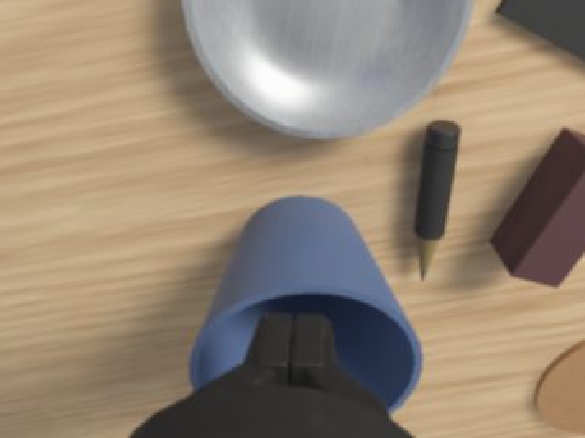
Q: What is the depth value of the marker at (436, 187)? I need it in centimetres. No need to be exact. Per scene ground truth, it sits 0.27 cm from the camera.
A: About 21 cm, going by the photo. Is 0.27 cm a typo?
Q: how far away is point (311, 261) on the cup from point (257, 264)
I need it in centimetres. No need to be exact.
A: 2 cm
